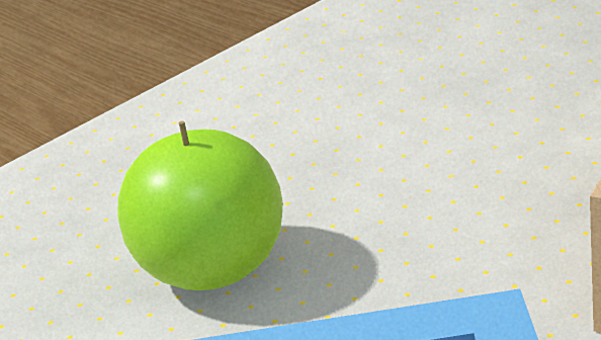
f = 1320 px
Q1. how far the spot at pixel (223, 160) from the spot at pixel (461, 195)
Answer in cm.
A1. 11.9 cm

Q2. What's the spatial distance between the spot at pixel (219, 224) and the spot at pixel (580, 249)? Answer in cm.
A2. 14.7 cm

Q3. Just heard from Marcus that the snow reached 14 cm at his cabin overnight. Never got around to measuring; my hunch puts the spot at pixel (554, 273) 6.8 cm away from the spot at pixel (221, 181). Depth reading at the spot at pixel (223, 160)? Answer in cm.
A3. 51.9 cm

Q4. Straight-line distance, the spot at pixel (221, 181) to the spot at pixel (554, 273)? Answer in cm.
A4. 13.7 cm

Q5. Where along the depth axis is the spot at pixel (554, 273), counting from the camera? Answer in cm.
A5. 52.5 cm

